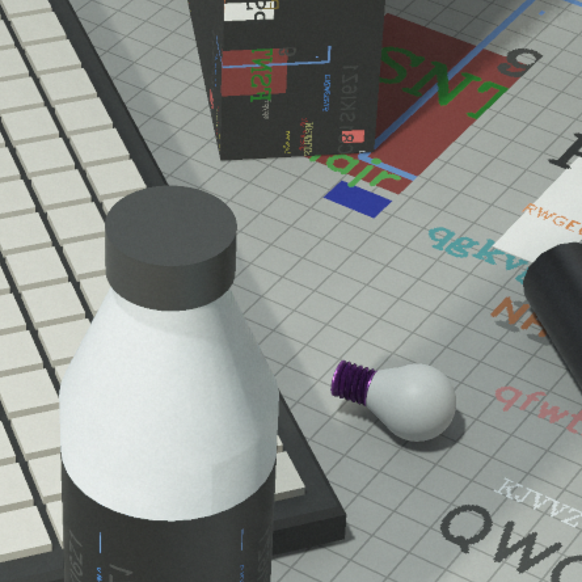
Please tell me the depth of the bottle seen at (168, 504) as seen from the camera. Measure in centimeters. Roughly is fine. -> The range from the camera to the bottle seen at (168, 504) is 59 cm.
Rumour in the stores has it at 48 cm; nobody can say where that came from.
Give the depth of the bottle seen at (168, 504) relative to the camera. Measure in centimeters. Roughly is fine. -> The depth at the bottle seen at (168, 504) is 59 cm.
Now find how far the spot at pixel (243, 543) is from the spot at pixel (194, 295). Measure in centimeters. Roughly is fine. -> Measured in 3D, the distance from the spot at pixel (194, 295) to the spot at pixel (243, 543) is 7 cm.
